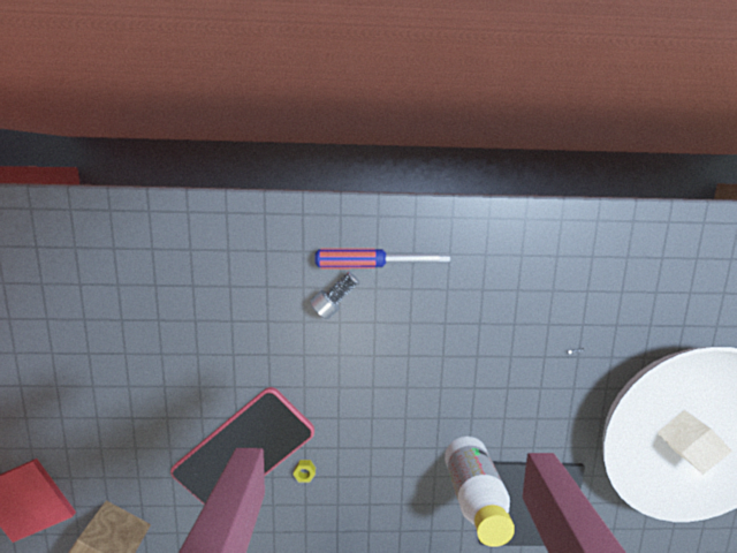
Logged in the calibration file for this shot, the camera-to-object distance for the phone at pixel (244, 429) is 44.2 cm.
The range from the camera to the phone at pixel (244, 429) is 44.2 cm.
